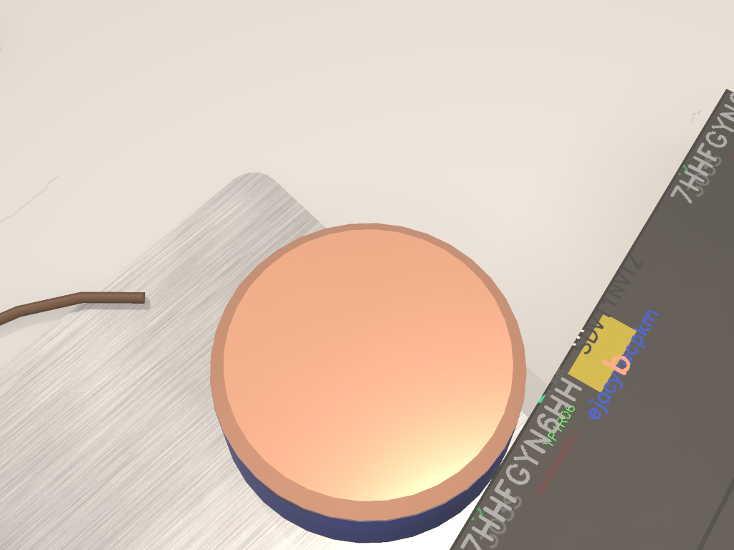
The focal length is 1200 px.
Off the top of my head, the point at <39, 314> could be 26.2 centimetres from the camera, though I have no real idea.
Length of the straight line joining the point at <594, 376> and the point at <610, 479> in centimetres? 2.8
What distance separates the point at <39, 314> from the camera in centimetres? 36.4
